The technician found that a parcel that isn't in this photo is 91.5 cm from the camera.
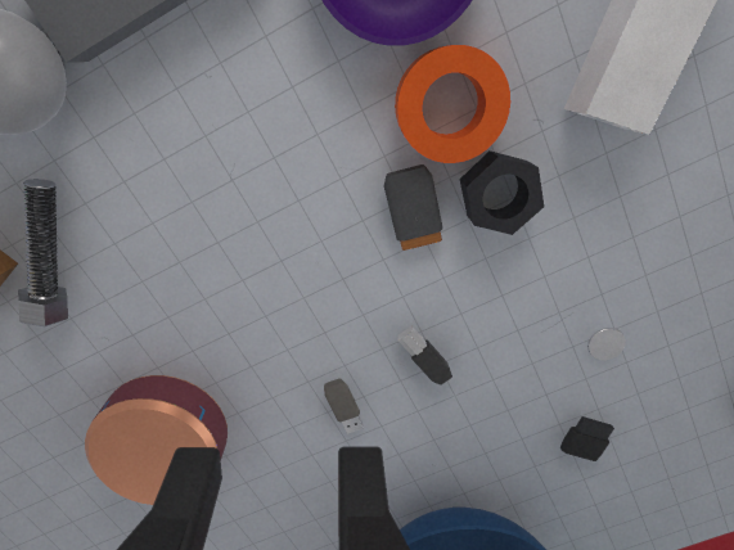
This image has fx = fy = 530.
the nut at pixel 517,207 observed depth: 29.9 cm
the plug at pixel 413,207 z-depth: 29.9 cm
